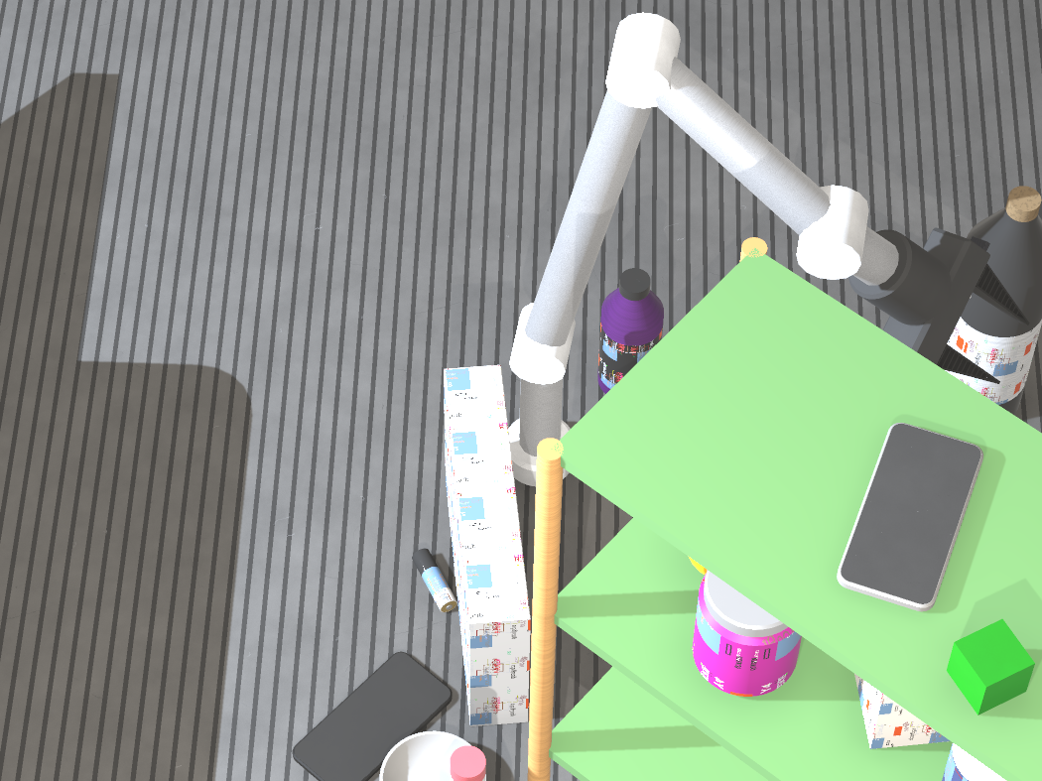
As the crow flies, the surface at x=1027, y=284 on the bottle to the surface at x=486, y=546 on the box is 1.9 ft.
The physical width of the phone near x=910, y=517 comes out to 0.2 ft.
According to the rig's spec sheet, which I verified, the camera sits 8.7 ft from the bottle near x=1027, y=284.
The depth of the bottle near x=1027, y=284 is 8.7 ft.
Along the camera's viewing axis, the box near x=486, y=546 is 8.3 ft out.
